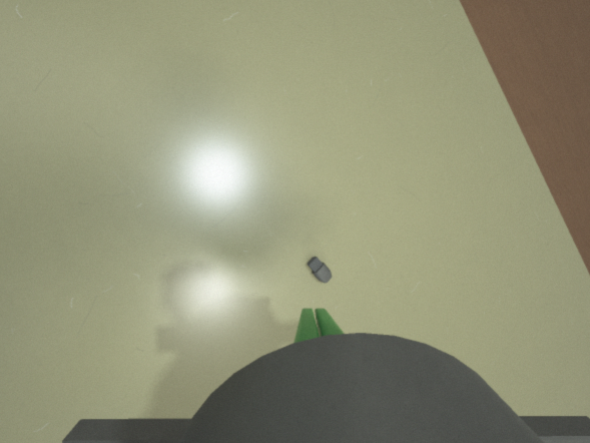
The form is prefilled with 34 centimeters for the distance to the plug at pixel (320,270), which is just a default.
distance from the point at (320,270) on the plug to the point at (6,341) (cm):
25
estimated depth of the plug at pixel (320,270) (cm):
25
